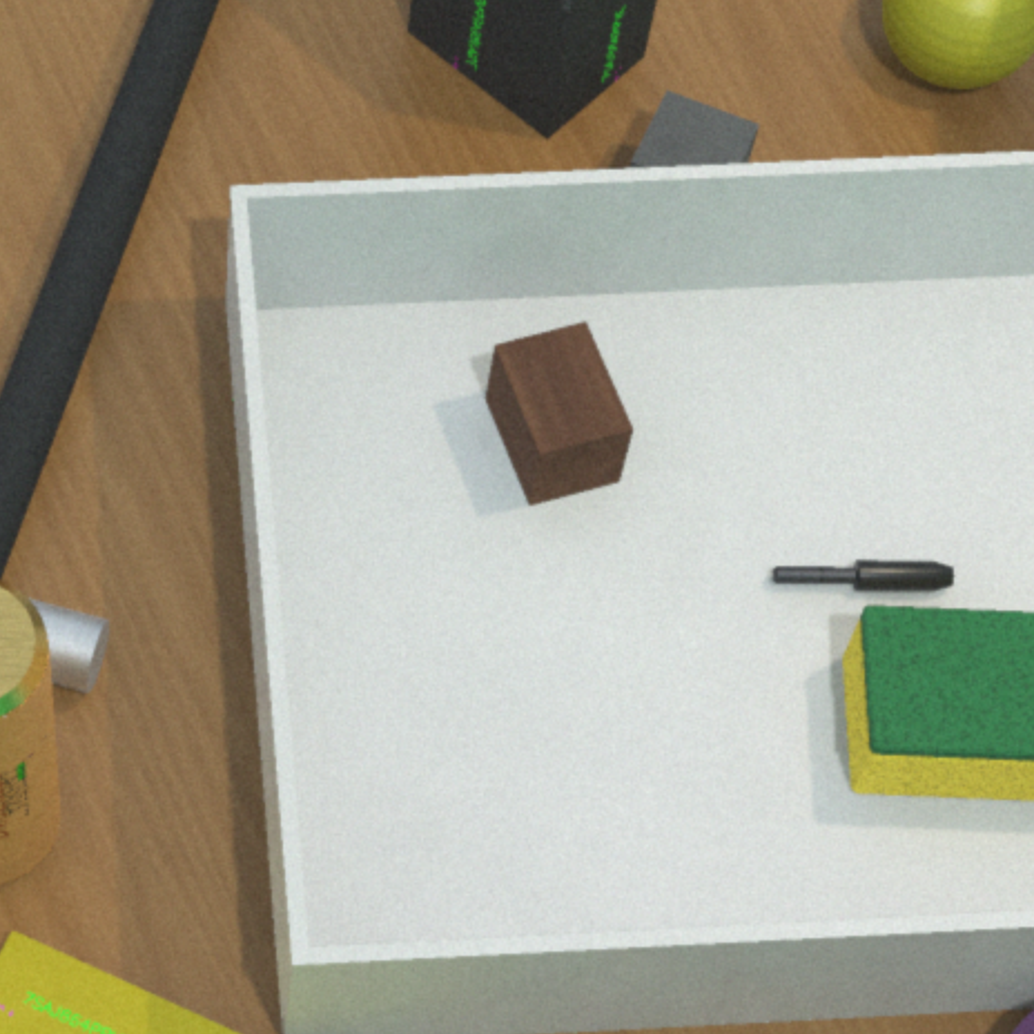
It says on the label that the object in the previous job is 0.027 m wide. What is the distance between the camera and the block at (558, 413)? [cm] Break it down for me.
True size ~ 4.6 cm
Opposite edges: (500, 436), (613, 390)
Apparent size = sqrt((613 - 500)**2 + (436 - 390)**2) = 122 px
Focal length ~ 3030 px
Distance from the camera = focal length * true size / apparent size = 3030 * 4.6 / 122 = 114.2 cm
